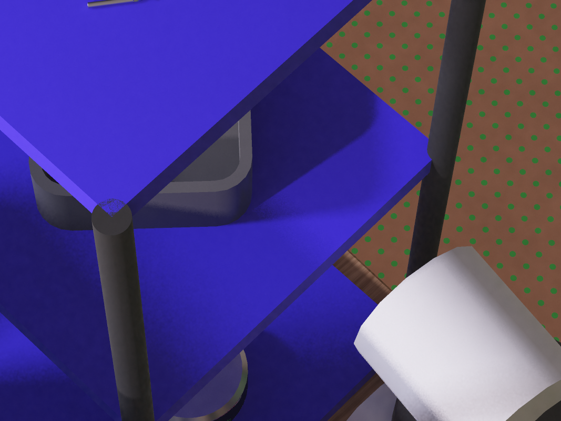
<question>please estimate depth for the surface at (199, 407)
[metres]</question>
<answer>1.55</answer>
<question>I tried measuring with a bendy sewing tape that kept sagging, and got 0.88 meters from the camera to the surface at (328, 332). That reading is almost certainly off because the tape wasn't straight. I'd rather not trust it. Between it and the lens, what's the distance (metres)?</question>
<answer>1.61</answer>
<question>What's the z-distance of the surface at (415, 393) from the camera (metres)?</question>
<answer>1.27</answer>
